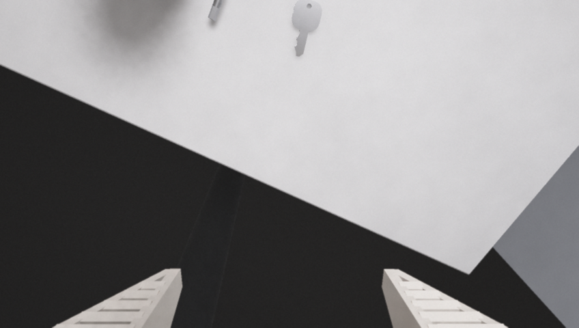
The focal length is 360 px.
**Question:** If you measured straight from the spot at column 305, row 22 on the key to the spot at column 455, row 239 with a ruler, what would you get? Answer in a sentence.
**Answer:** Taking depth into account, the spot at column 305, row 22 on the key and the spot at column 455, row 239 are 10.6 inches apart.

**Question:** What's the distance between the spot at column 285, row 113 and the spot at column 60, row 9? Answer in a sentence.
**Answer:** In the real scene, the spot at column 285, row 113 and the spot at column 60, row 9 are separated by 7.9 inches, point to point.

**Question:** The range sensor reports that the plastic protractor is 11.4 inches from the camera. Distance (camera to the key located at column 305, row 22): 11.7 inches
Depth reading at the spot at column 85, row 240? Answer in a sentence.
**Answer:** The z-distance from the camera to the spot at column 85, row 240 is 56.9 inches.

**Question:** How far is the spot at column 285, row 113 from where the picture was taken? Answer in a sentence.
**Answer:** The range from the camera to the spot at column 285, row 113 is 13 inches.

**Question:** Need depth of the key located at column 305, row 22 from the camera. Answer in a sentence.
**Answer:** Relative to the camera, the key located at column 305, row 22 sits at a depth of 11.7 inches.

